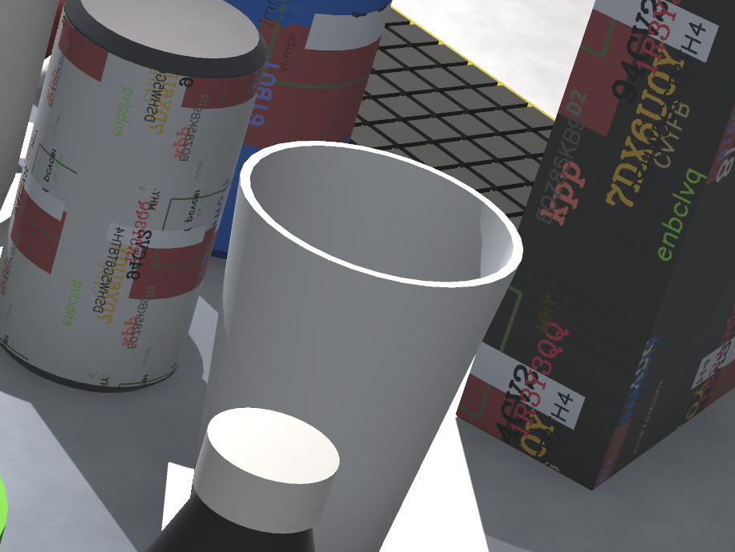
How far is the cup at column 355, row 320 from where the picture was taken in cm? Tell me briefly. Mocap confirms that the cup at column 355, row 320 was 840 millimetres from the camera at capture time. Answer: 84 cm from the camera.
